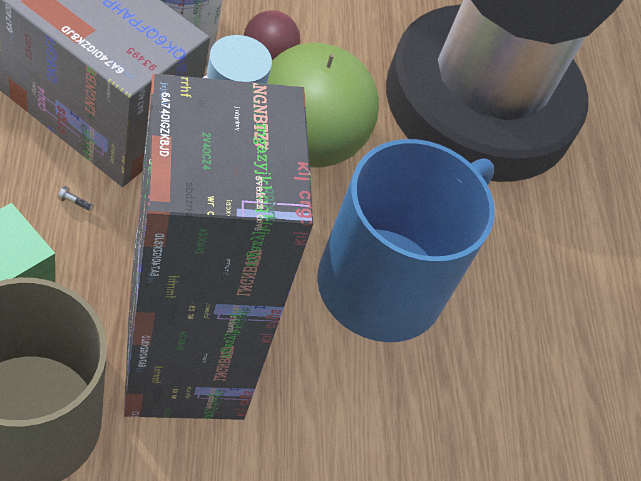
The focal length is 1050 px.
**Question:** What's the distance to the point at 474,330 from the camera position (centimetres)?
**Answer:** 65.8 centimetres.

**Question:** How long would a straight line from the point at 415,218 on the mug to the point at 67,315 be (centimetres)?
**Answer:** 23.4 centimetres.

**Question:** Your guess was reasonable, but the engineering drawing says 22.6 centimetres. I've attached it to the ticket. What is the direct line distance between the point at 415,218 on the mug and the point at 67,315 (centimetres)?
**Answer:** 22.6 centimetres.

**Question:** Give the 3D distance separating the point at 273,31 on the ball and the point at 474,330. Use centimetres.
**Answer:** 23.4 centimetres.

